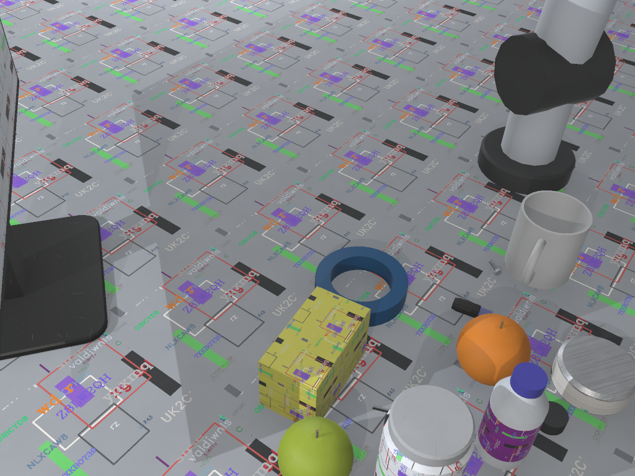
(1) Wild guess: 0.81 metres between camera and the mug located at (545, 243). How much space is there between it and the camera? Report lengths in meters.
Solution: 0.77 metres.
